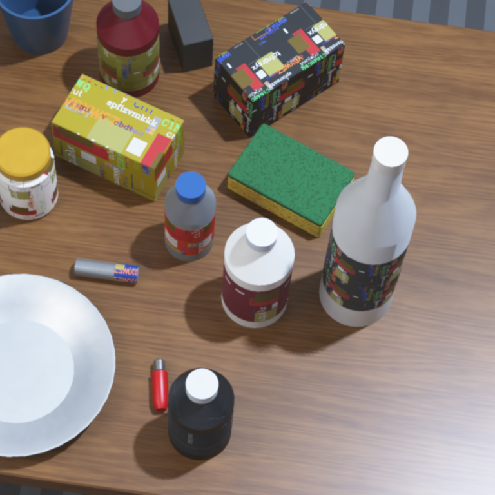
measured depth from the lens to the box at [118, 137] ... 1.7 m
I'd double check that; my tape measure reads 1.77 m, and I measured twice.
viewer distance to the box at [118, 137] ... 1.77 m
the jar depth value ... 1.71 m
